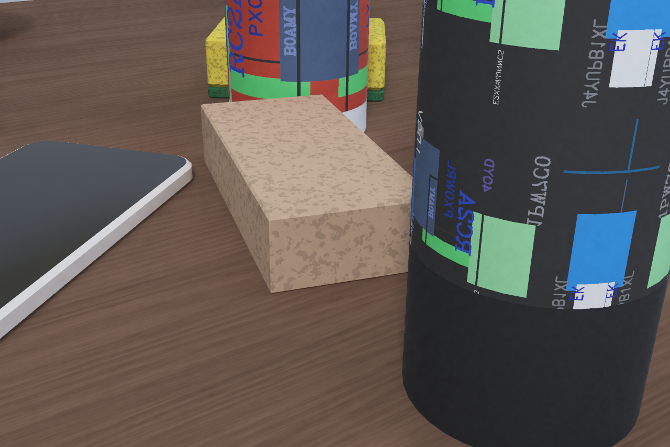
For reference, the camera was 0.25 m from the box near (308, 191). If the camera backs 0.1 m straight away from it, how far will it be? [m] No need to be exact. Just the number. 0.35
